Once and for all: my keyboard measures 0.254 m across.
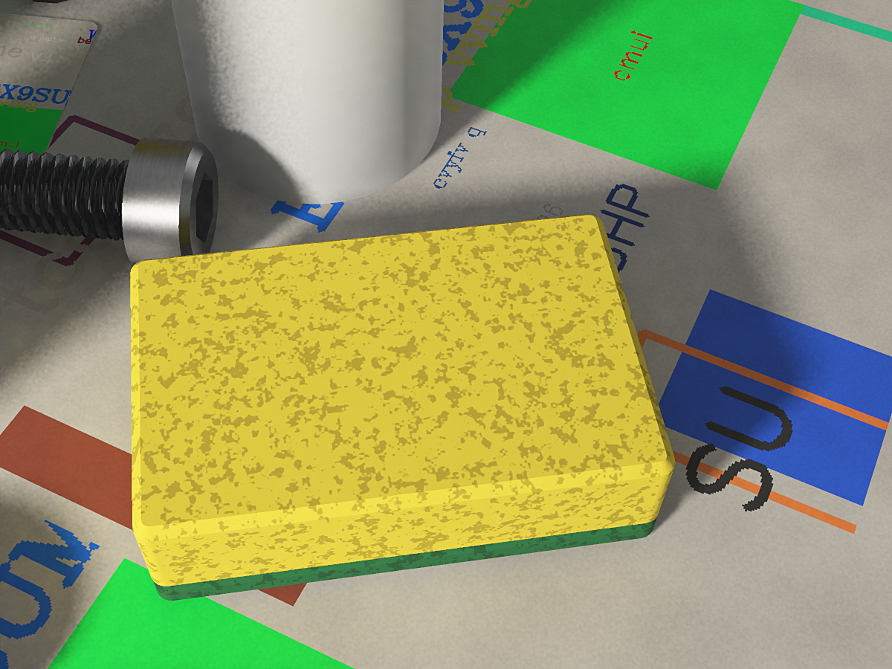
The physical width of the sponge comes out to 0.072 m.
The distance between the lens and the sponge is 0.245 m.
